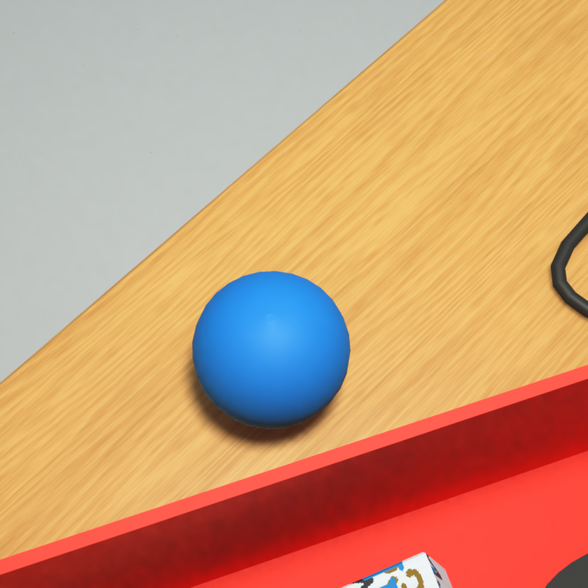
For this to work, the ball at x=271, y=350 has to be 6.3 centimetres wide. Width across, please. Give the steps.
Depth ≈ 43.5 cm
Edges: (193, 337), (348, 362)
Span in the image = √((348 − 193)² + (362 − 337)²) = 157 px
Focal length ≈ 1060 px
Physical span = depth × span in the image ÷ focal length = 43.5 × 157 ÷ 1060 = 6.4 cm
